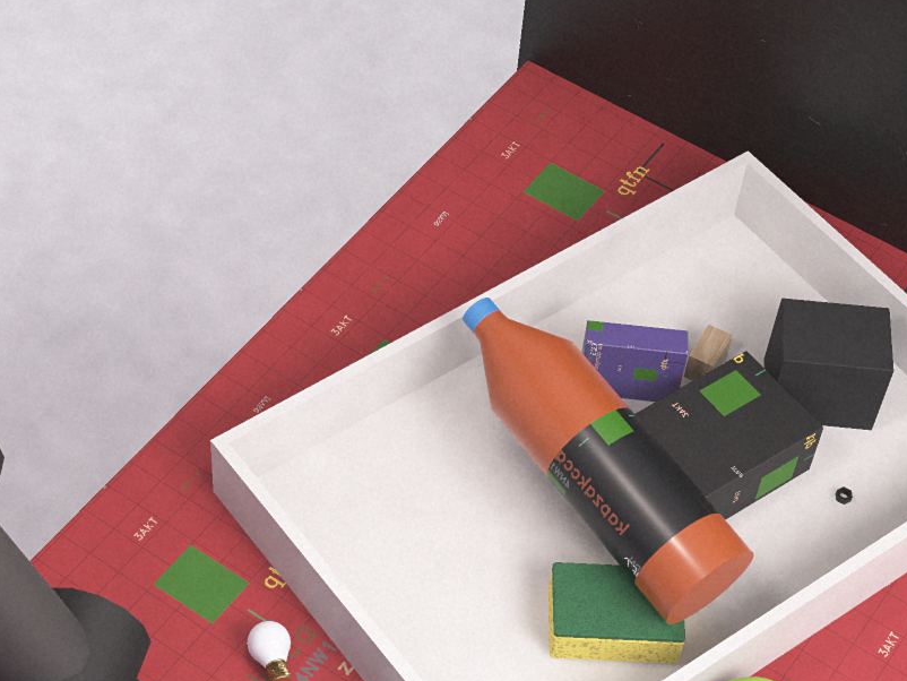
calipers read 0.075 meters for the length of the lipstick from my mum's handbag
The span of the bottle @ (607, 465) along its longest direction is 0.32 meters.
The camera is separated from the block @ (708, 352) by 1.85 meters.
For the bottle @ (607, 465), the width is 0.09 meters.
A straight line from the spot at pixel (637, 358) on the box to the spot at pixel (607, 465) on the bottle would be 0.19 meters long.
